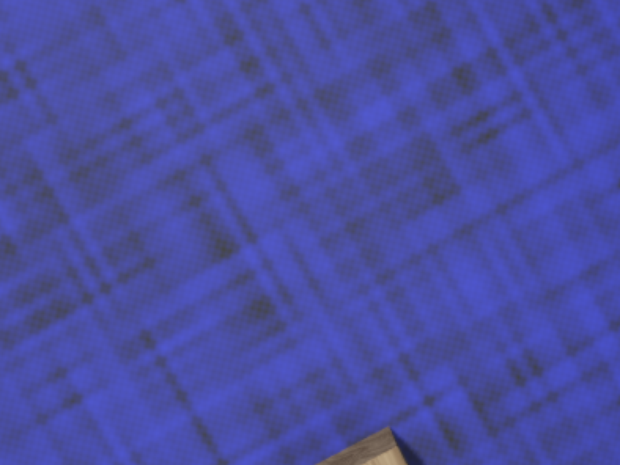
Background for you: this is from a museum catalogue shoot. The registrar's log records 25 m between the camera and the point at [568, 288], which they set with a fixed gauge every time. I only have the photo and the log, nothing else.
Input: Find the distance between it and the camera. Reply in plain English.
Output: Roughly 25.3 centimetres. The 25 m figure must have the wrong number or unit.
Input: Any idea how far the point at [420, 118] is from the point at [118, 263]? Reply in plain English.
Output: Roughly 9.4 centimetres in a straight line.
